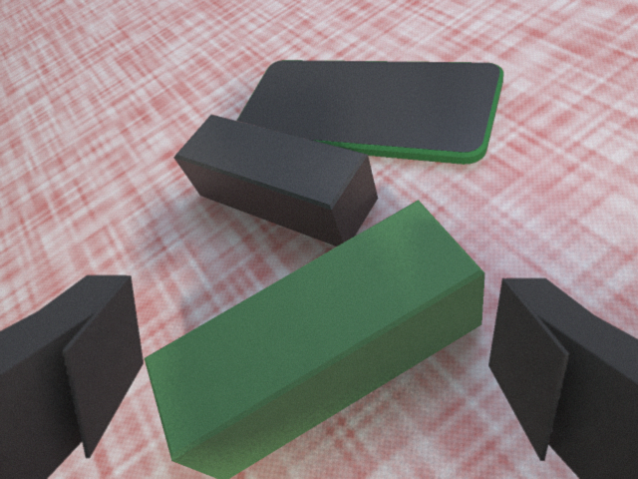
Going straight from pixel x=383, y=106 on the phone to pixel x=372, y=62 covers 4.1 centimeters.
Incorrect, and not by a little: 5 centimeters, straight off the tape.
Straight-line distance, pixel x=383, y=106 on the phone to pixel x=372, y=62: 5 centimeters.
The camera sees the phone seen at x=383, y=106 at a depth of 32.4 centimeters.
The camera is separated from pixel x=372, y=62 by 35.4 centimeters.
